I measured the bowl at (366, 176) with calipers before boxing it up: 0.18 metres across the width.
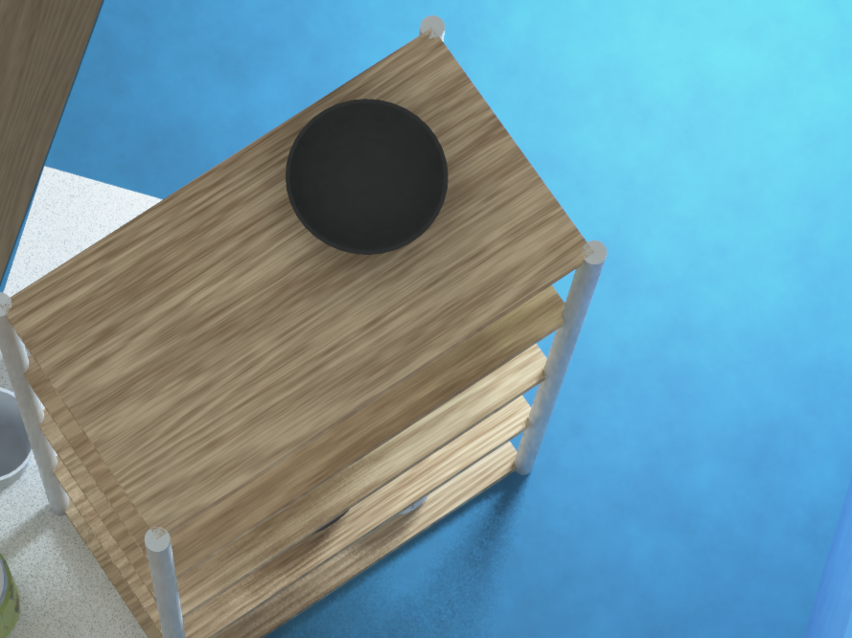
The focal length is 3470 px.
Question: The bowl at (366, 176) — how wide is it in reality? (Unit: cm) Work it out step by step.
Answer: Real size = 18.0 cm (as stated)
No estimate is needed, so the answer is 18.0 cm.
